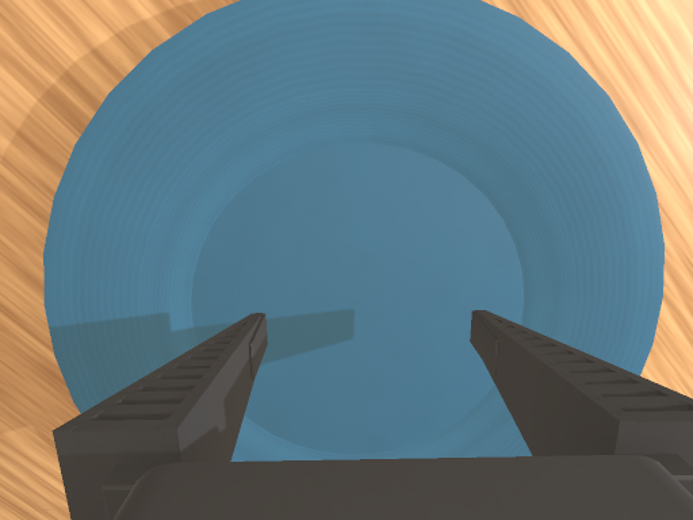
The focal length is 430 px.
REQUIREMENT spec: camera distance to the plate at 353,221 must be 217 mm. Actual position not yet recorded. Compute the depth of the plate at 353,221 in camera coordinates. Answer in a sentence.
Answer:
Measured from the camera, the plate at 353,221 is 172 mm away.
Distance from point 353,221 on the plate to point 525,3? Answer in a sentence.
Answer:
Between point 353,221 on the plate and point 525,3, the distance is 102 mm.
